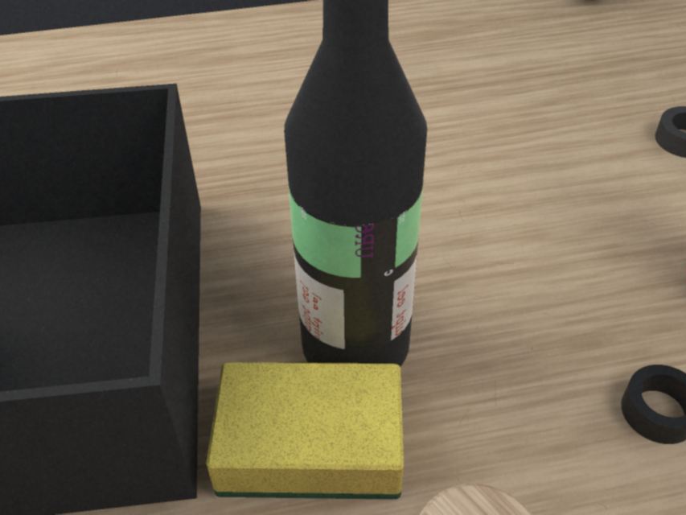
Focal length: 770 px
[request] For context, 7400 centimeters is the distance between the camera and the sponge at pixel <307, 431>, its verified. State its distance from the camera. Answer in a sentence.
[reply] Roughly 45.2 centimeters. The 7400 centimeters figure must have the wrong number or unit.
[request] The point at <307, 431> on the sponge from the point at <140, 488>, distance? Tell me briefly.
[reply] I get 10.2 centimeters.
